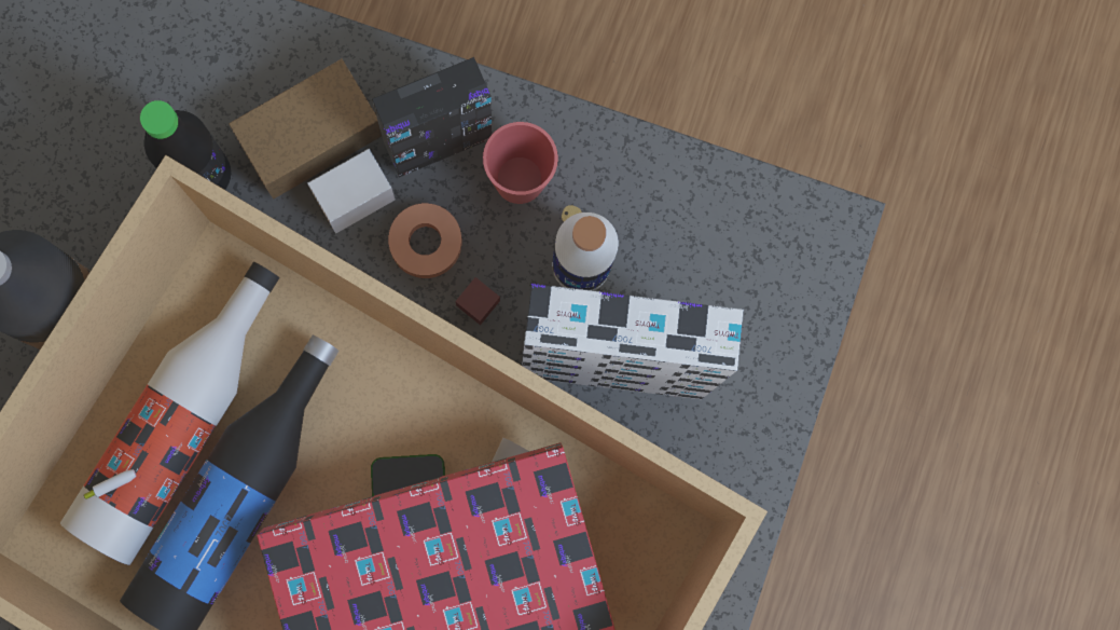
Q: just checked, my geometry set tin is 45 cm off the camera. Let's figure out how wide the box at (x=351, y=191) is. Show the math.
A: Distance from the camera ≈ 172.3 cm
Edge pixels: (321, 208), (382, 174)
Apparent size = √((382 − 321)² + (208 − 174)²) = 70 px
Focal length ≈ 1800 px
Physical size = distance from the camera × apparent size ÷ focal length = 172.3 × 70 ÷ 1800 = 6.7 cm
